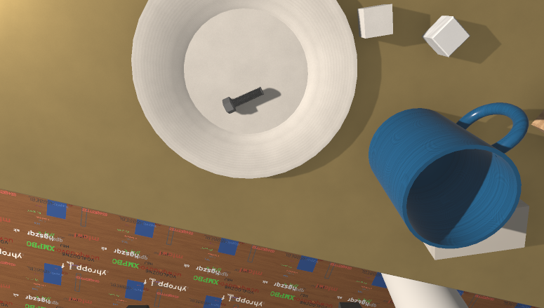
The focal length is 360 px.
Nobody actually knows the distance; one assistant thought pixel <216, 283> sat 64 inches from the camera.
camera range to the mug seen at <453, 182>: 13 inches
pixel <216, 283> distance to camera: 53 inches
